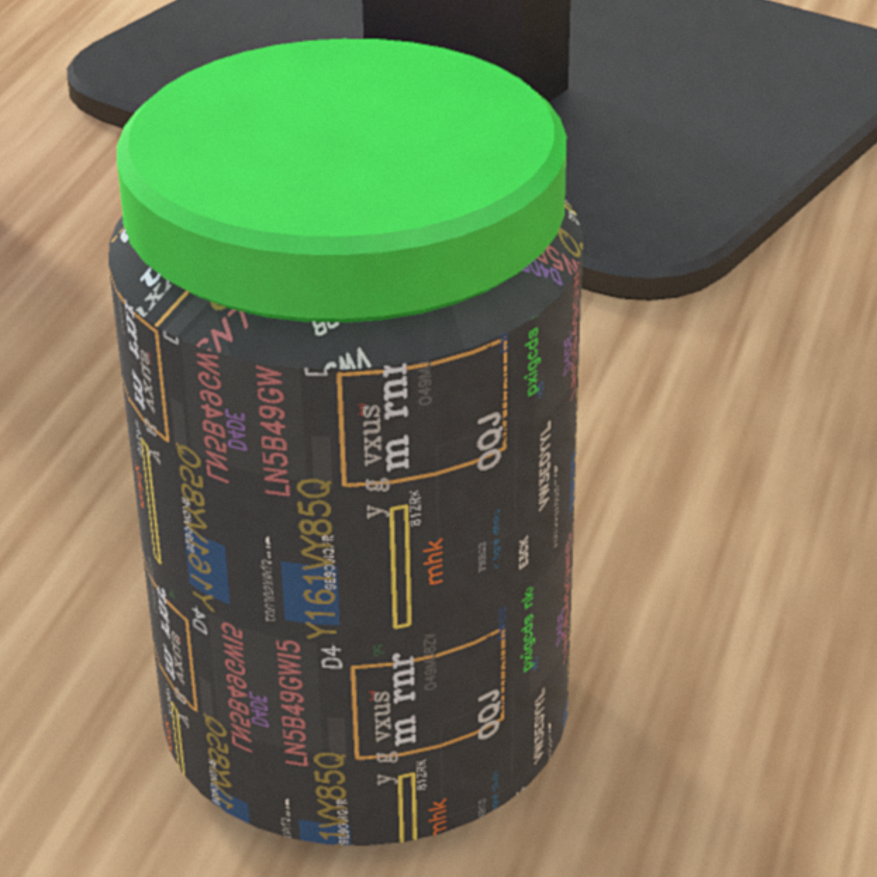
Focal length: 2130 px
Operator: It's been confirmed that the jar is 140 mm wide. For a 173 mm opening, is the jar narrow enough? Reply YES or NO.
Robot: YES
